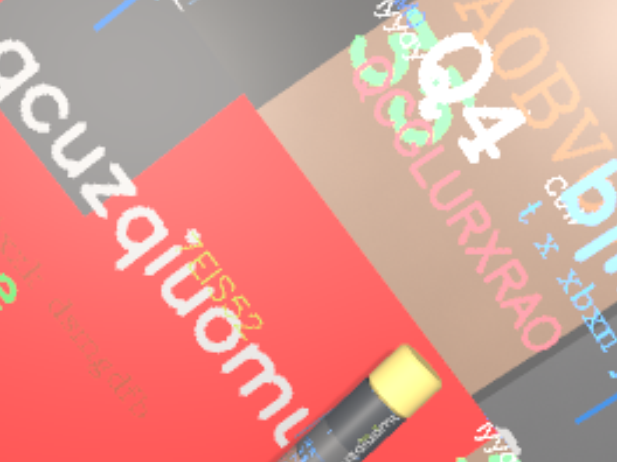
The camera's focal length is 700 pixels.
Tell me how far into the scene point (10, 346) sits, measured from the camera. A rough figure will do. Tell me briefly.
Approximately 20 cm.
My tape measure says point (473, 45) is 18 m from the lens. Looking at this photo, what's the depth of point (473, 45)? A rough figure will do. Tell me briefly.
That 18 m doesn't fit this picture. I'd estimate 18 cm.
